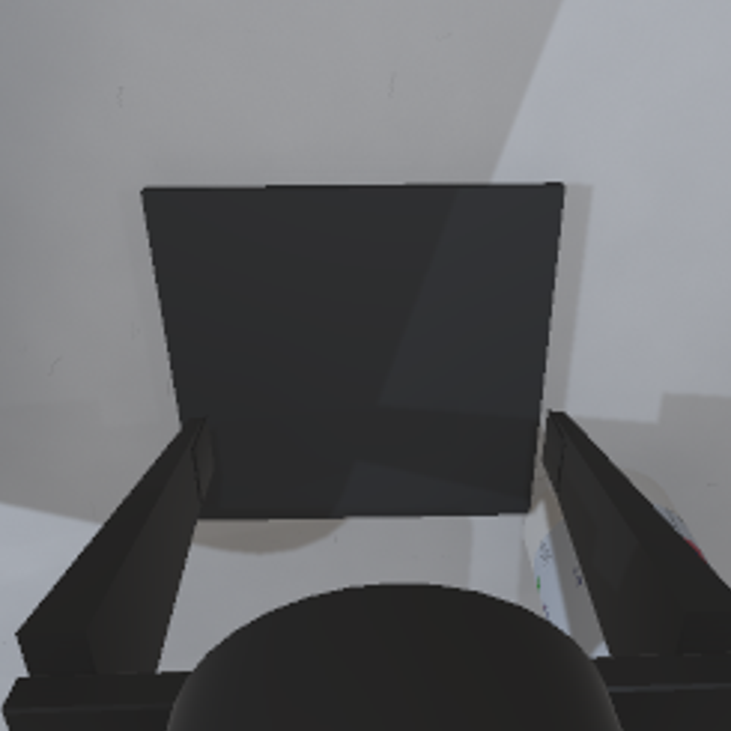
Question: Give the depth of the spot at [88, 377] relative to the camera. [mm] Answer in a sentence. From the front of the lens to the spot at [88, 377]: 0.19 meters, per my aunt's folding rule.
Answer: That's given as 190 mm.

